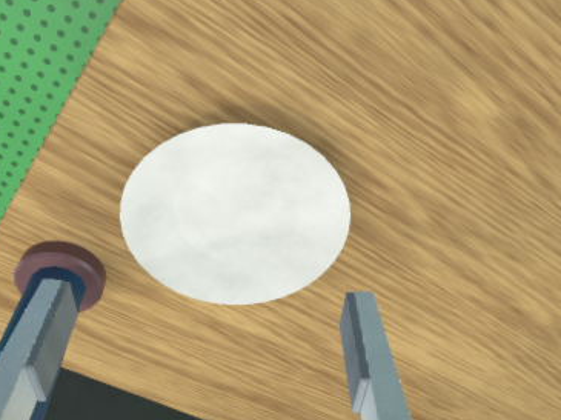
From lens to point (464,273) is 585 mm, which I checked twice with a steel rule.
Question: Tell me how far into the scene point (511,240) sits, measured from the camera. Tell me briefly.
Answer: 559 mm.

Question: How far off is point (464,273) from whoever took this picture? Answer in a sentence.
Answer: The stated value is 585 mm.

